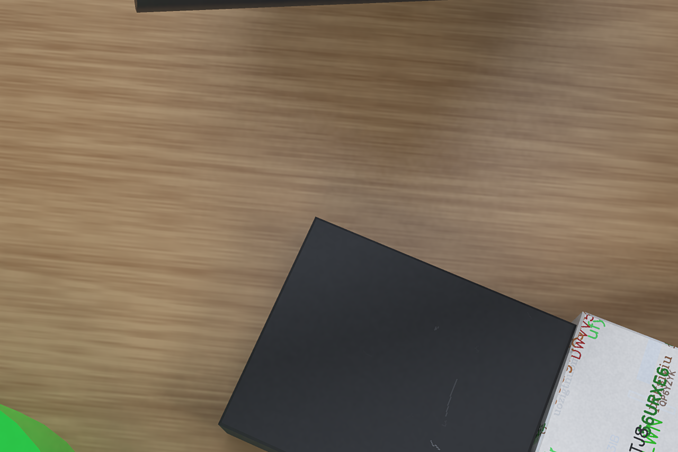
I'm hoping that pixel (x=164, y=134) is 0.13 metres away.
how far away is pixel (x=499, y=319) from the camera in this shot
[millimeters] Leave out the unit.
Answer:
282
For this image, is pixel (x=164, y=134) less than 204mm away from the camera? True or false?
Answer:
False
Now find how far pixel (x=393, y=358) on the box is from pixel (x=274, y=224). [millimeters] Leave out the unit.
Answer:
66
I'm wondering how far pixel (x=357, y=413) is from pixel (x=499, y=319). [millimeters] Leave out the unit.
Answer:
49
